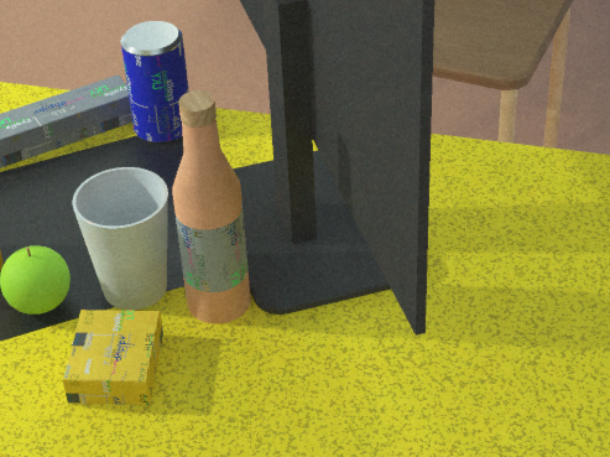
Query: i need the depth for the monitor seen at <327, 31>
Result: about 40.7 inches
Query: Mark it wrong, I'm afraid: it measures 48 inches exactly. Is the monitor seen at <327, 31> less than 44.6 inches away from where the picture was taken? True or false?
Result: false
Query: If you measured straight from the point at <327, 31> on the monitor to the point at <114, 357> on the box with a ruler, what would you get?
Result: about 15.7 inches
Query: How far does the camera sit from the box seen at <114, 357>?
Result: about 51.5 inches
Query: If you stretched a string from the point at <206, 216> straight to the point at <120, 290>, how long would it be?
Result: about 6.4 inches
